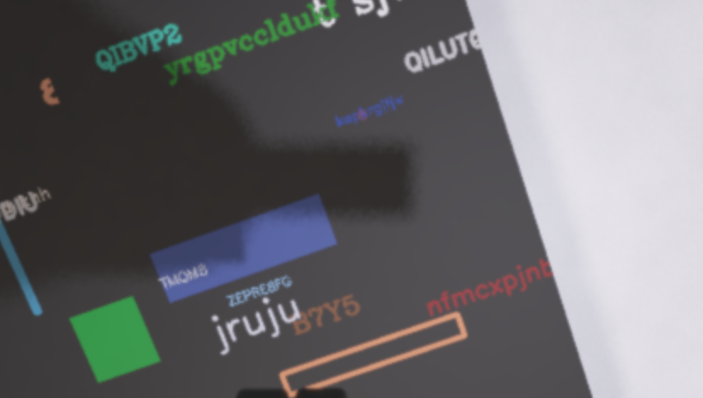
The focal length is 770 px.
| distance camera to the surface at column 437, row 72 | 20 cm |
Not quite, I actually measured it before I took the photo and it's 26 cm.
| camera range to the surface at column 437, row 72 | 26 cm |
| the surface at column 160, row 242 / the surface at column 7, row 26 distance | 9 cm |
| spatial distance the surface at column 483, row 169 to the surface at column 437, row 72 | 4 cm |
